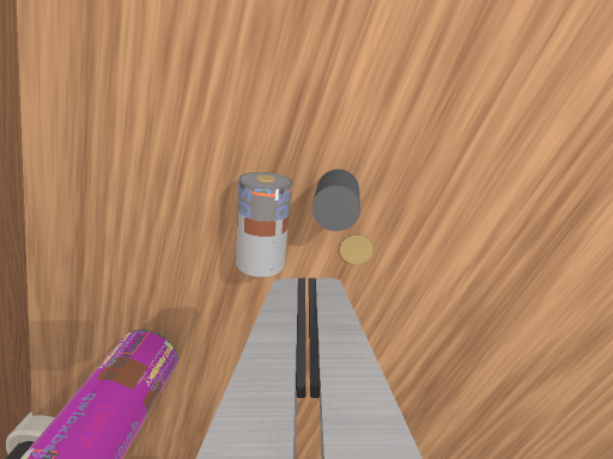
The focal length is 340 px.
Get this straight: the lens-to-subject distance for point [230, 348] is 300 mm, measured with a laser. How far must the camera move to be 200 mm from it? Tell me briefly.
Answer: That would be 100 mm.
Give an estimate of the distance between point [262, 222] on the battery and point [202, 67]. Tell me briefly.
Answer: 100 mm
